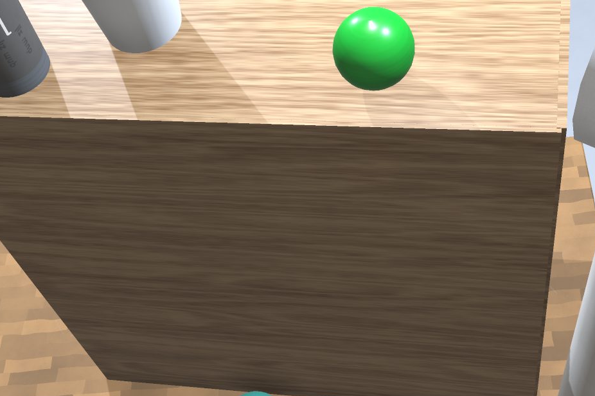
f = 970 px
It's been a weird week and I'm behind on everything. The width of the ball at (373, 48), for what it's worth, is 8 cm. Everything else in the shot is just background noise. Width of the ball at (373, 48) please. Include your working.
Real size = 8.0 cm, as given
No estimate is needed, so the answer is 8.0 cm.
